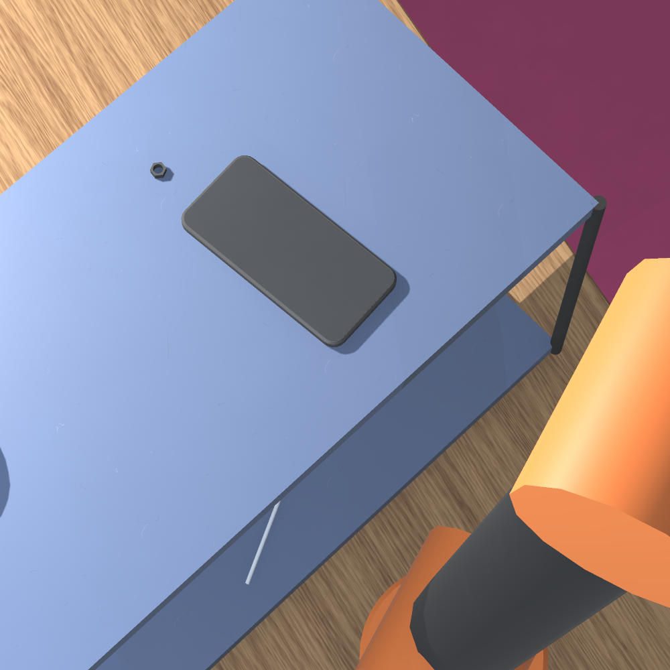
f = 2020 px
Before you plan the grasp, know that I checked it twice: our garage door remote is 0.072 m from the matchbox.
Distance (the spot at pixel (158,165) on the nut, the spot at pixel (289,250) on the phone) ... 0.11 m
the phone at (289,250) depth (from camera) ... 1.35 m
